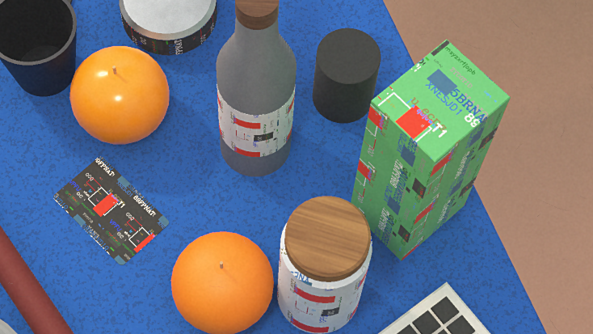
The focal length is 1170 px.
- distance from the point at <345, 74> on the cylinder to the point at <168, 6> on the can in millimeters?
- Approximately 176mm
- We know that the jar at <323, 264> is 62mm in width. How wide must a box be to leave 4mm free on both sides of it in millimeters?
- 70mm
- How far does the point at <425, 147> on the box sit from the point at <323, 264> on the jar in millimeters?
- Approximately 108mm
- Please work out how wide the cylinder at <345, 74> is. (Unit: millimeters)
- Approximately 51mm
